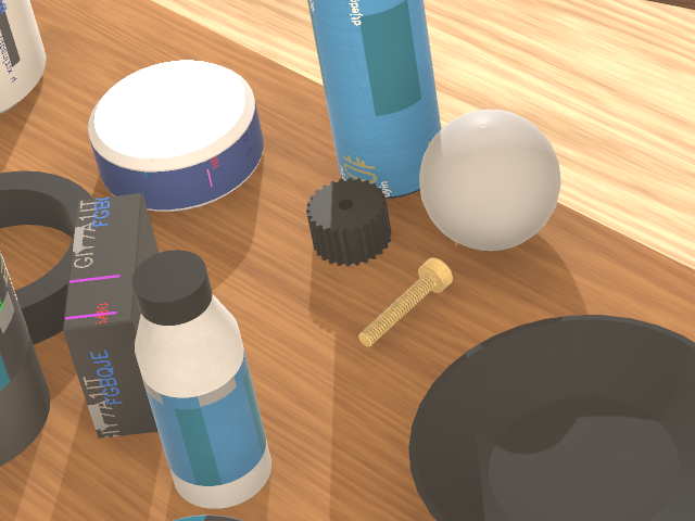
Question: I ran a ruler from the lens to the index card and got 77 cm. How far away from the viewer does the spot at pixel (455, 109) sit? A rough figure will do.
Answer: The spot at pixel (455, 109) sits about 213 cm away.

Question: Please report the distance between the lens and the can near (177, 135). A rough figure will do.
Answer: The depth is 101 cm.

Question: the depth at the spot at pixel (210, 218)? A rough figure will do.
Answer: Close to 102 cm.

